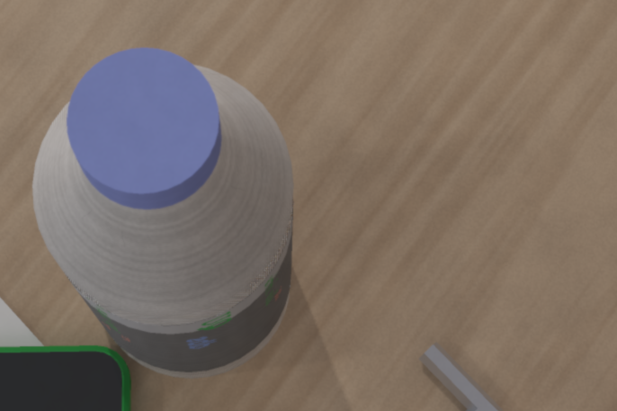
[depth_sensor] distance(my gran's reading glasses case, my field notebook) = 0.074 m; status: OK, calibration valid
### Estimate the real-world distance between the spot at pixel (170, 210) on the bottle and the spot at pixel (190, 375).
0.14 m

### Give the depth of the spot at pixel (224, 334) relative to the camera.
0.379 m

